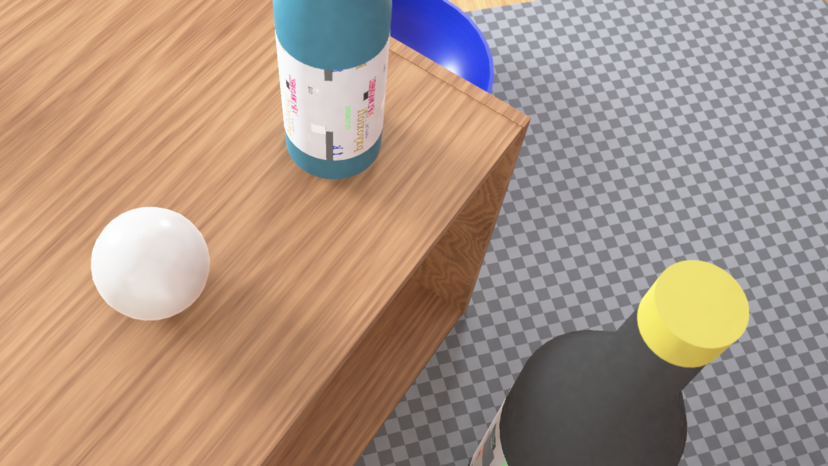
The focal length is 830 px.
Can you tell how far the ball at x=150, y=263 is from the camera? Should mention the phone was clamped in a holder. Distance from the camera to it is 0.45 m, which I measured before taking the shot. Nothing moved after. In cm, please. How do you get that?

Depth ~ 45.0 cm (given)
There's nothing to calculate: the depth is 45.0 cm.
